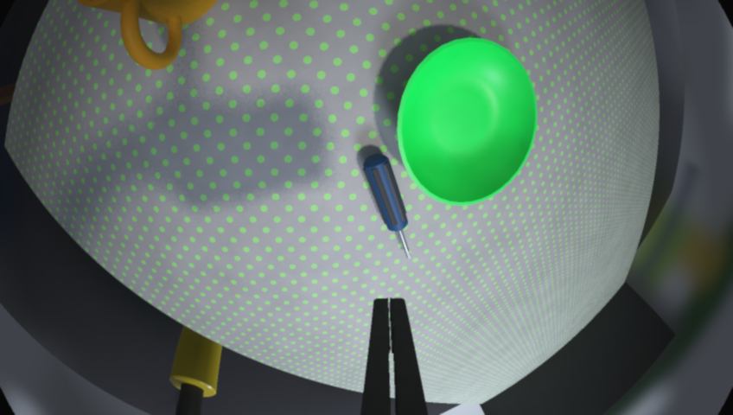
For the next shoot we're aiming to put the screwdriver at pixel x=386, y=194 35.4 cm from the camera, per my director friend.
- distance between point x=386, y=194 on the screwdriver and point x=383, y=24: 13 cm
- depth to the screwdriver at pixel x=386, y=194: 19.5 cm
